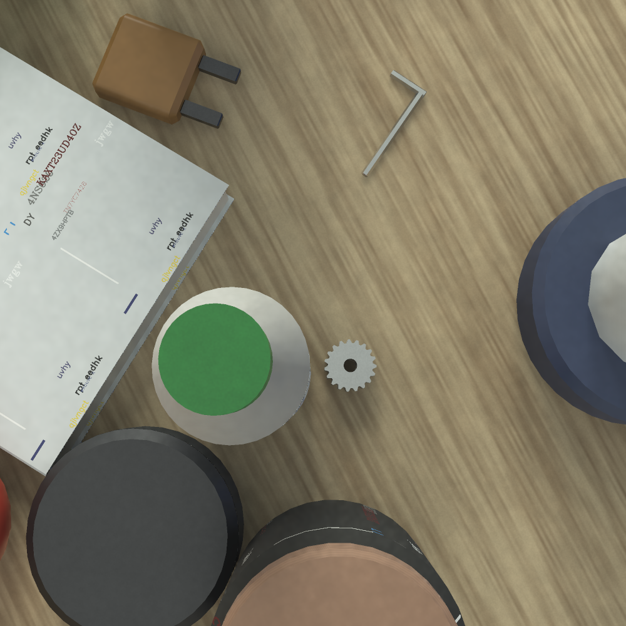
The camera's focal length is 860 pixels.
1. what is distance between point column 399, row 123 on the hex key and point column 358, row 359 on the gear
Somewhere around 11 cm.
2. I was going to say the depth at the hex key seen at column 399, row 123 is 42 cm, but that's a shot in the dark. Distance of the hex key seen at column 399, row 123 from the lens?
Roughly 39 cm from the viewpoint.
